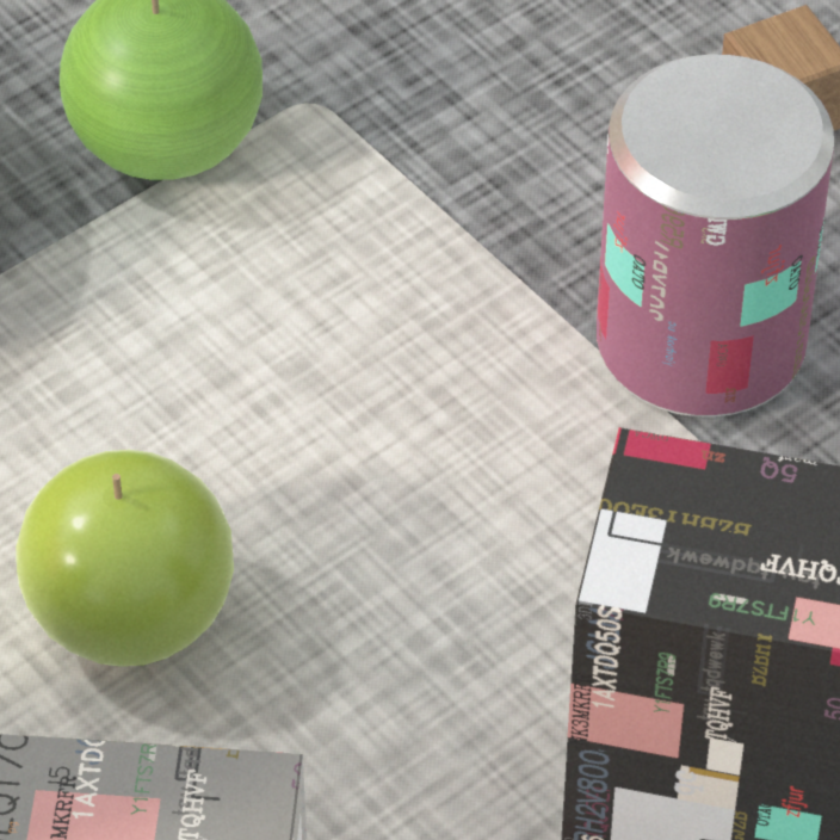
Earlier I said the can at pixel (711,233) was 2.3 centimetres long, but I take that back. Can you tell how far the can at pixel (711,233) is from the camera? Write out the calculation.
Real size ≈ 12.5 cm
Edges: (703, 415), (726, 55)
Size in the image = √((726 − 703)² + (415 − 55)²) = 361 px
Focal length ≈ 3440 px
Depth = focal length × real size ÷ size in the image = 3440 × 12.5 ÷ 361 = 119.1 cm
